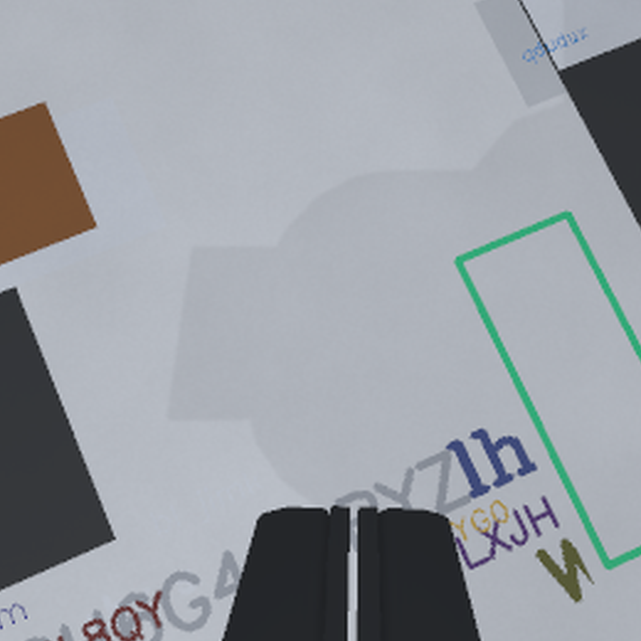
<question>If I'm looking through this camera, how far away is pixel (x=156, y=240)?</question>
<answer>18 cm.</answer>
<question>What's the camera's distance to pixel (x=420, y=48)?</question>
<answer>19 cm.</answer>
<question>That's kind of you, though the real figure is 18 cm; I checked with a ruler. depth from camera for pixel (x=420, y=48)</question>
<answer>18 cm.</answer>
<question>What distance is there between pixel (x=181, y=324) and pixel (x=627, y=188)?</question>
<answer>8 cm.</answer>
